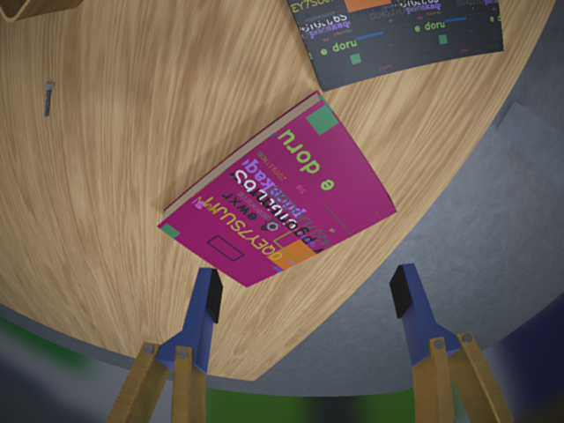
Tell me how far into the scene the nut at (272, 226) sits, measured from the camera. Depth: 264 millimeters.
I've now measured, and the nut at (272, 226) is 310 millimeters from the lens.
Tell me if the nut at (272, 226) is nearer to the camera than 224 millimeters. Nope.
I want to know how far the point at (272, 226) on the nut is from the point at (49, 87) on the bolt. Straight line: 304 millimeters.
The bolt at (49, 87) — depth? Depth: 205 millimeters.
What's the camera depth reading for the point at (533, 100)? Depth: 928 millimeters.
